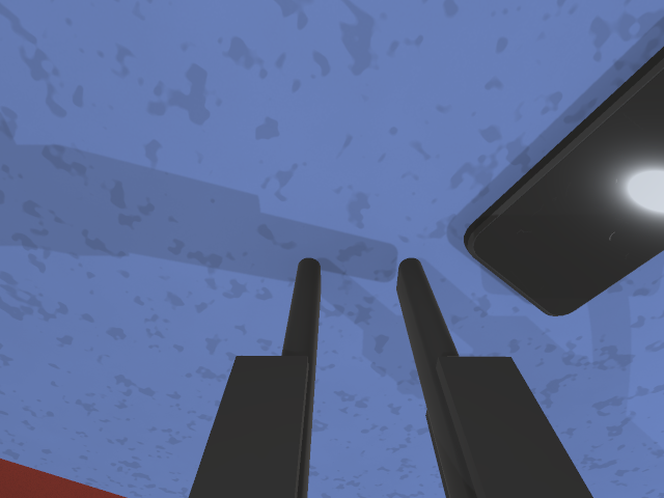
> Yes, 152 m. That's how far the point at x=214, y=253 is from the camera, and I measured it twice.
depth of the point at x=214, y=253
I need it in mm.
Roughly 152mm. The 152 m figure must have the wrong number or unit.
